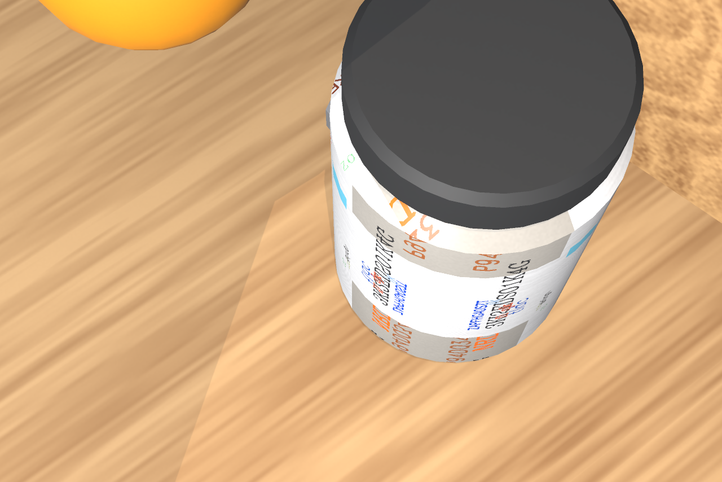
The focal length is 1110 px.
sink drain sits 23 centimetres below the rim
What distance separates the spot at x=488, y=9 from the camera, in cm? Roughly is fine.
22 centimetres.
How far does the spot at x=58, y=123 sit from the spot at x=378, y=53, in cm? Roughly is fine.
15 centimetres.
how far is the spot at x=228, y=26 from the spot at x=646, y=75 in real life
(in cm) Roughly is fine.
13 centimetres.
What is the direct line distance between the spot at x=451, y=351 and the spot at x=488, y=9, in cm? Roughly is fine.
10 centimetres.
